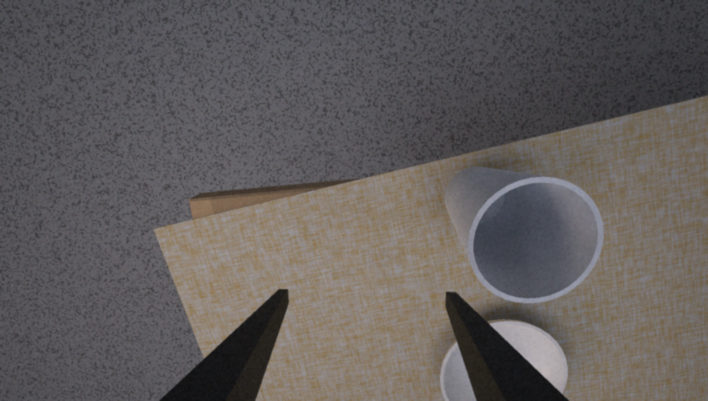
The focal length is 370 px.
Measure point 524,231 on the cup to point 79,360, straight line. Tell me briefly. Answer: The distance is about 64 in.
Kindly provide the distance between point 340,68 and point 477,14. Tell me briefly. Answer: approx 16.1 in
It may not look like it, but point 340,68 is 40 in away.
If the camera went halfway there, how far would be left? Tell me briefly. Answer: That would be 20 in.
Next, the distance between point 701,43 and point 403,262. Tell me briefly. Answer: It comes to 47.3 in.
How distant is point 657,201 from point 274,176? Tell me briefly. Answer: Straight line: 36.8 in.
